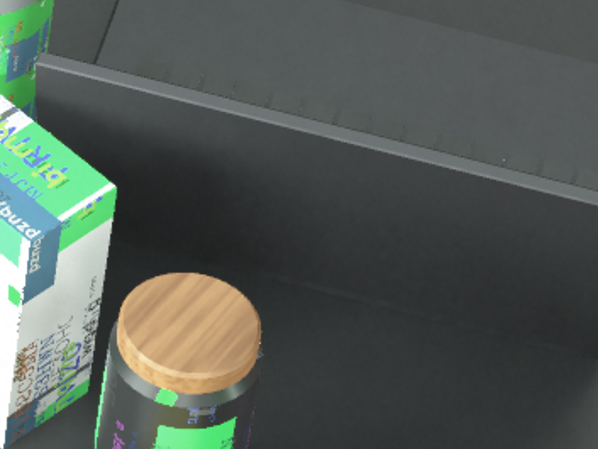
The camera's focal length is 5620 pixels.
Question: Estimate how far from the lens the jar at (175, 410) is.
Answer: 274cm.

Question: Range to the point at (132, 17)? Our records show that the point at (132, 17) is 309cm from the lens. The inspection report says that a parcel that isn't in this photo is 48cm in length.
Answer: 309cm.

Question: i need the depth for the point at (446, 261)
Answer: 290cm.

